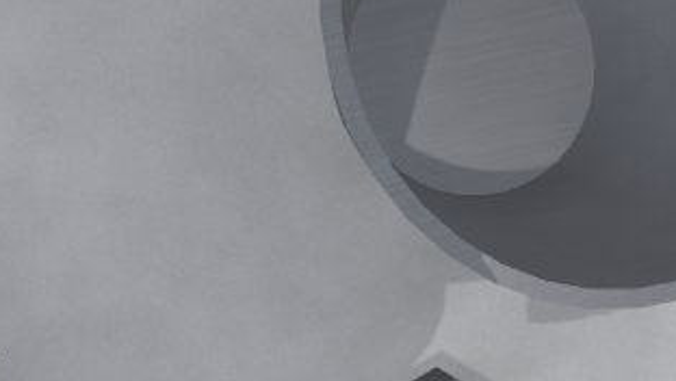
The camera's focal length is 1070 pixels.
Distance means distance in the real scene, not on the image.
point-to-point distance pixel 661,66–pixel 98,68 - 0.116 metres
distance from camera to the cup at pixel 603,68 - 0.238 metres
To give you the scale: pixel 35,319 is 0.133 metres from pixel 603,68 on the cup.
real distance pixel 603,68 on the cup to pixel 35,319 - 0.133 metres
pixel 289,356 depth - 0.236 metres
